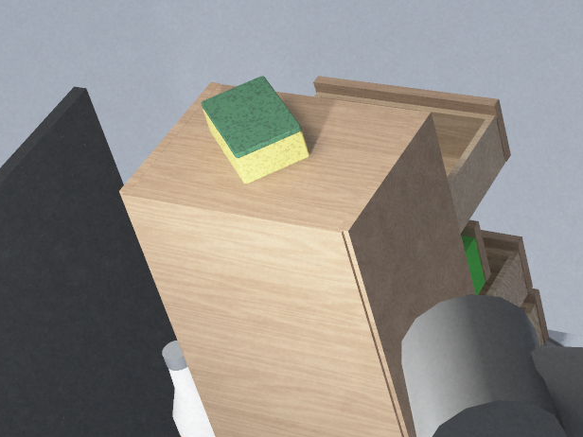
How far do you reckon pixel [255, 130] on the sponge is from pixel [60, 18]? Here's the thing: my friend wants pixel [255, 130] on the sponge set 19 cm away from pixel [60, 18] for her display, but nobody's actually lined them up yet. Around 319 cm, point to point.
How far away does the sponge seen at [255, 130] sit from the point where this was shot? Depth: 173 cm.
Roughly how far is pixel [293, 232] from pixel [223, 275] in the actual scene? Somewhere around 13 cm.
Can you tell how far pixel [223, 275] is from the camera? Approximately 177 cm.
